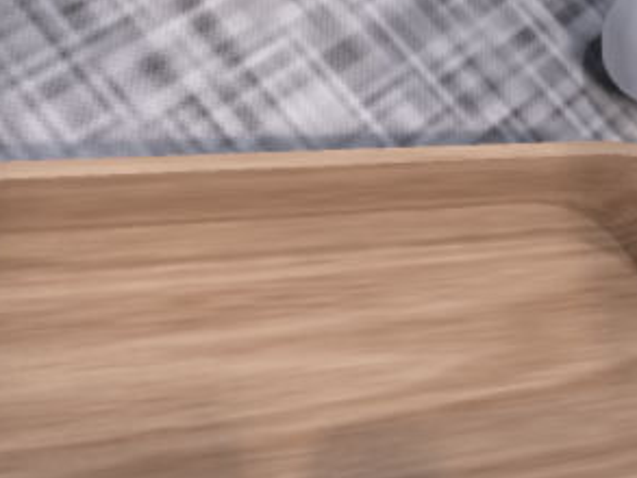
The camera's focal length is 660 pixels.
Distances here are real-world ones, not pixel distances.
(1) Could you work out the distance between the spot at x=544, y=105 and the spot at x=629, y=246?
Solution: 49 millimeters.
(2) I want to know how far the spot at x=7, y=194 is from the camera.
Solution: 125 millimeters.
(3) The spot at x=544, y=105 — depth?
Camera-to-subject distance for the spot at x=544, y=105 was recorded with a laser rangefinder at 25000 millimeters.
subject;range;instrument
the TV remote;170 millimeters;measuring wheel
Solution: About 217 millimeters, going by the photo. Is 25000 millimeters a typo?
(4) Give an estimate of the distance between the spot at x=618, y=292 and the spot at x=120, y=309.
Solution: 138 millimeters.
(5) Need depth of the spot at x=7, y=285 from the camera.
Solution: 141 millimeters.
